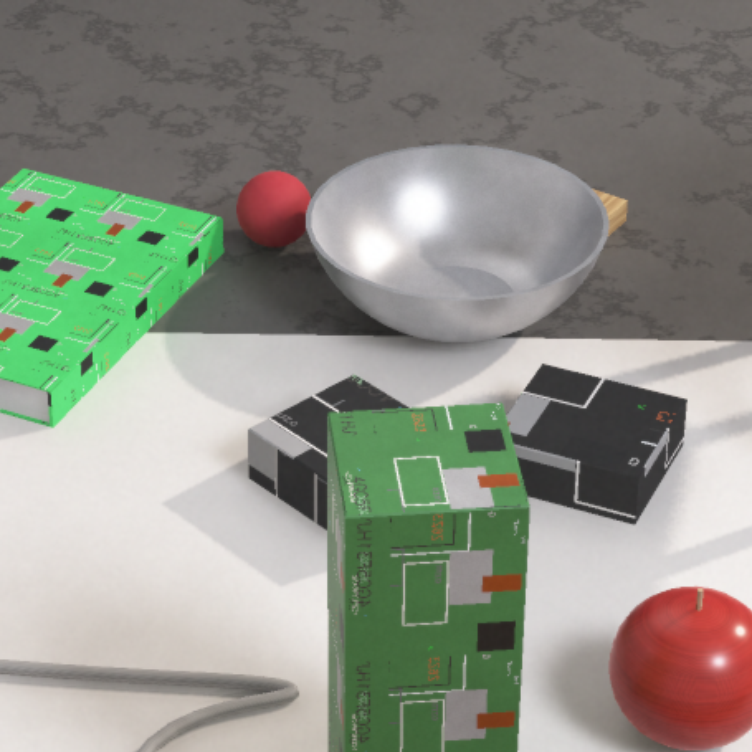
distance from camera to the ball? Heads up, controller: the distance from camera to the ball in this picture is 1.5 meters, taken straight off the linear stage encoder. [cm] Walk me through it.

Distance = 150.0 cm (as stated)
Answer: 150.0 cm
